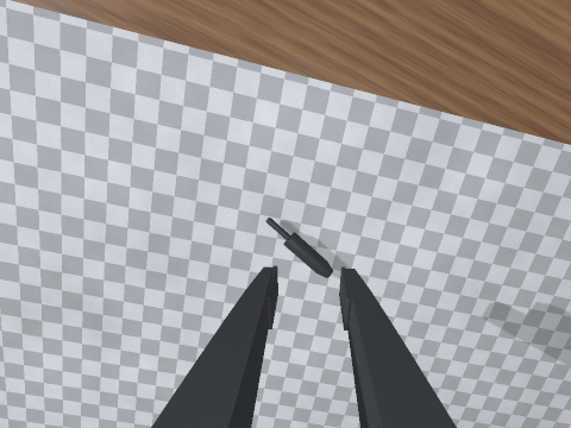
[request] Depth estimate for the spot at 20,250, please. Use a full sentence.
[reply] The camera depth at the spot at 20,250 is 7.6 in.
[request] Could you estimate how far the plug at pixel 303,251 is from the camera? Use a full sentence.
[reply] The camera depth at the plug at pixel 303,251 is 6.6 in.
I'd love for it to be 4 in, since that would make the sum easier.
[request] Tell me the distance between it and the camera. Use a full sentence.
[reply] Seen from the camera, the plug at pixel 303,251 lies at a depth of 6.6 in.
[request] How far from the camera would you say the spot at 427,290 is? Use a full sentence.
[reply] The distance from the camera to the spot at 427,290 is 7 in.
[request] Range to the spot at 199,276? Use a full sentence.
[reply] Measured from the camera, the spot at 199,276 is 7.4 in away.
